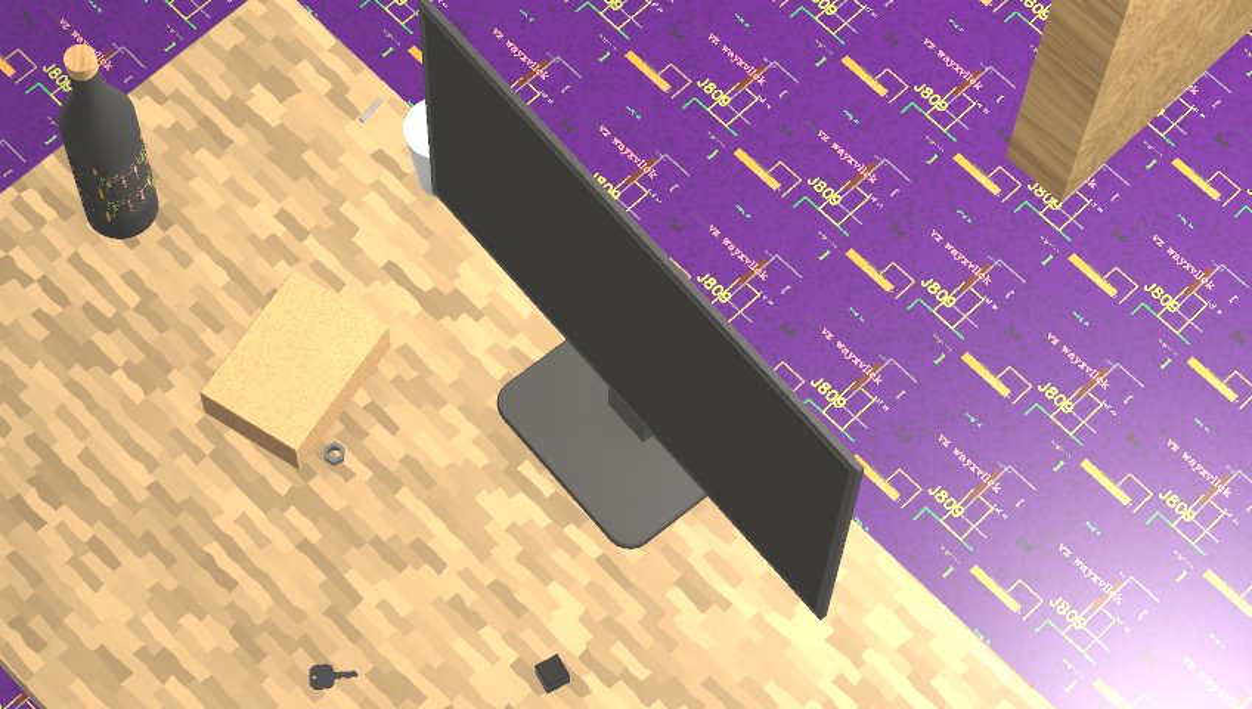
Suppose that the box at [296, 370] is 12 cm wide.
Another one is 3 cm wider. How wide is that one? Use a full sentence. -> That would be 15 cm.
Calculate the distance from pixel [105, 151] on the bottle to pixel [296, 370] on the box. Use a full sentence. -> Measured in 3D, the distance from pixel [105, 151] on the bottle to pixel [296, 370] on the box is 28 cm.
